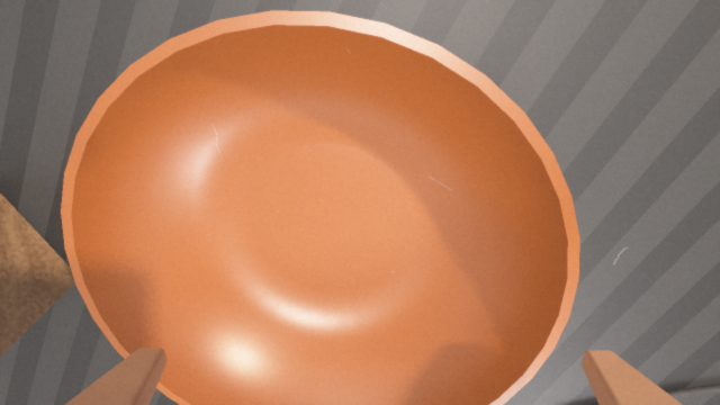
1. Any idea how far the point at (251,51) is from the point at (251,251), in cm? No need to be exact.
Roughly 8 cm.
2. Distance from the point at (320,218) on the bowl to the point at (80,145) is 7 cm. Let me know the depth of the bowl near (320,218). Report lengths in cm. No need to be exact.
Depth: 16 cm.
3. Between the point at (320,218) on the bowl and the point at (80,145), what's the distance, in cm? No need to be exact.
I get 7 cm.
